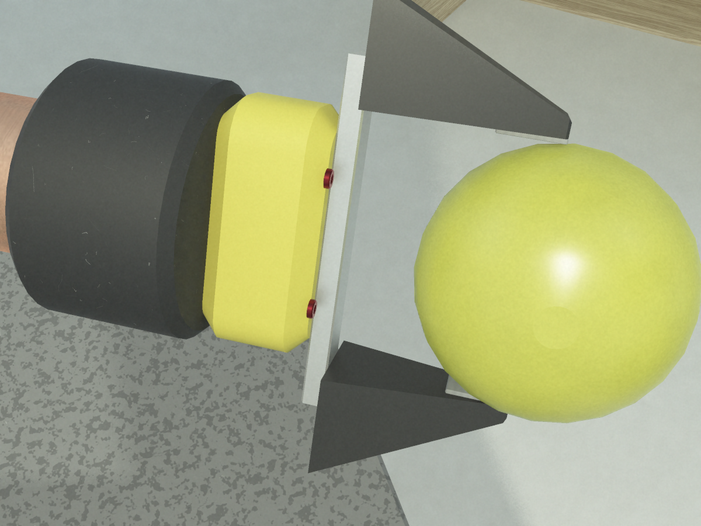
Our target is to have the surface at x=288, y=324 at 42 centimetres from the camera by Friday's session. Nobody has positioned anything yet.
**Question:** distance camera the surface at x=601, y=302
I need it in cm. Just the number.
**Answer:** 16.6

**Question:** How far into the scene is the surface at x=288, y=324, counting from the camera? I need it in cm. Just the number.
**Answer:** 20.5

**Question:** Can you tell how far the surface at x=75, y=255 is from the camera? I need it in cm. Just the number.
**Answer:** 19

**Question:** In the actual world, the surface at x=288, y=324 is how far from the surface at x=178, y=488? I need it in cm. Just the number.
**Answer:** 14.9

